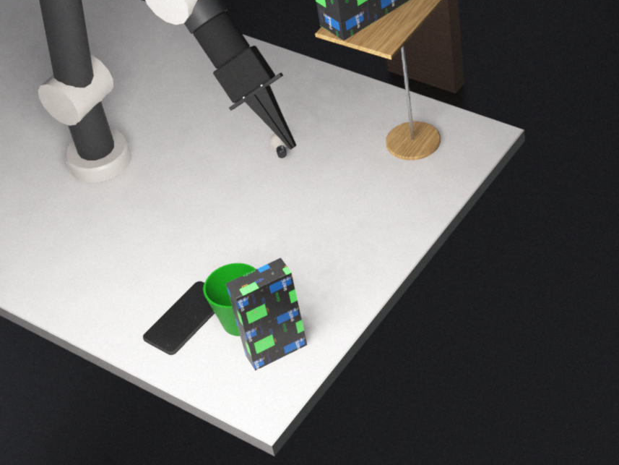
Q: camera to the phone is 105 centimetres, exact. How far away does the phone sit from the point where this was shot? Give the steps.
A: Distance ~ 105.0 cm (your figure)
Answer: 105.0 cm
